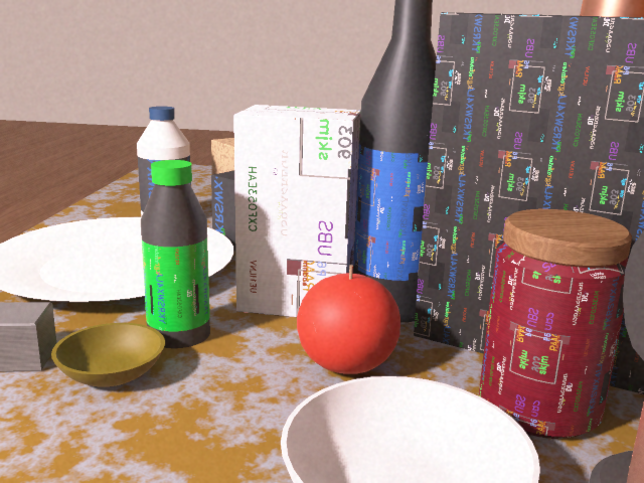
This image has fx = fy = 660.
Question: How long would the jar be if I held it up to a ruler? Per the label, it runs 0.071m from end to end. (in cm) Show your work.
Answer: Physical span ≈ 7.1 cm, as given
Answer: 7.1 cm
